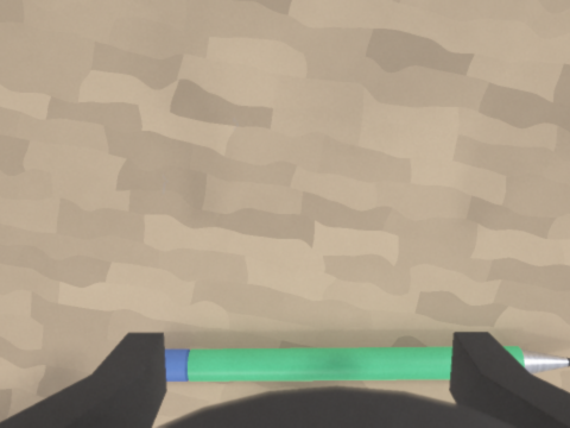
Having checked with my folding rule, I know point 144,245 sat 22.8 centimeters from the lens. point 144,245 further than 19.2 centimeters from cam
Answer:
yes
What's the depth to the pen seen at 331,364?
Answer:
22.3 centimeters
